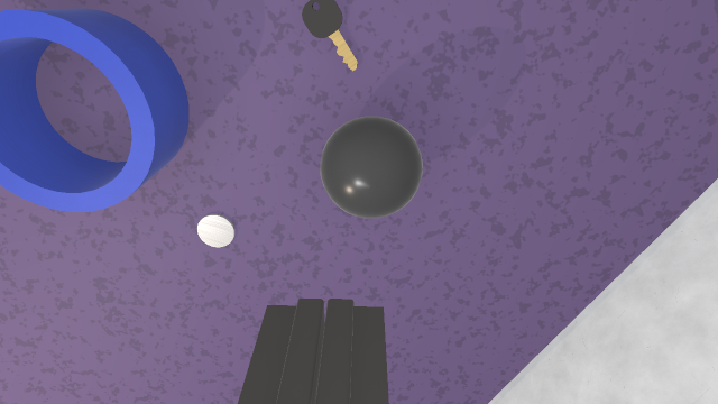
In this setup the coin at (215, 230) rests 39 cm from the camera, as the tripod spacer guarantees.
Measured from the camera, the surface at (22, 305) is 42.8 cm away.
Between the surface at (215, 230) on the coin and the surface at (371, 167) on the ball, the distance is 17.9 cm.
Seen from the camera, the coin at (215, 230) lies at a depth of 39 cm.
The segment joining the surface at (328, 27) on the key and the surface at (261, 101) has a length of 7.8 cm.
